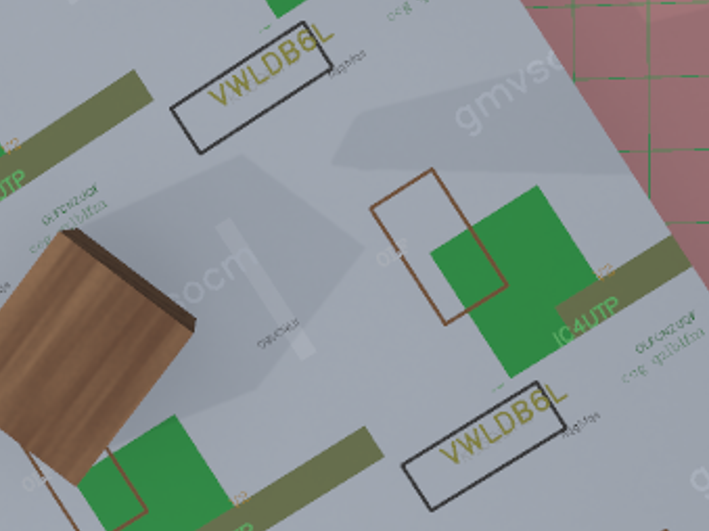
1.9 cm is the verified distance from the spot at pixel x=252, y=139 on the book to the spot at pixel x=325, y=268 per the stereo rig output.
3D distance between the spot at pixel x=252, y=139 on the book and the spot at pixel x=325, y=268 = 1.9 cm.
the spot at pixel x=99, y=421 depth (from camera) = 12.1 cm.
